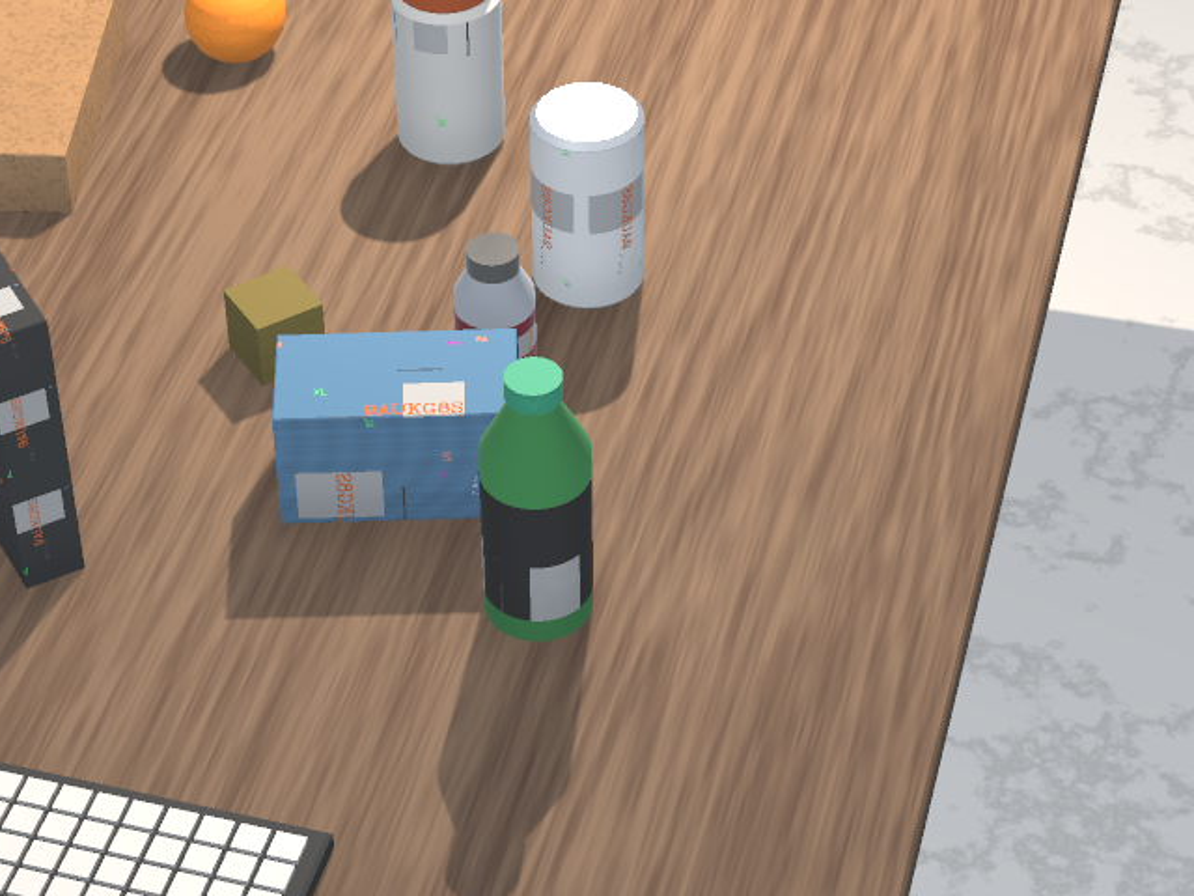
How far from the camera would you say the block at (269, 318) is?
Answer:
~1.86m
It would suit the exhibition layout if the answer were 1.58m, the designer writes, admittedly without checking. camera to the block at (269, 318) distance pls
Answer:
~1.86m
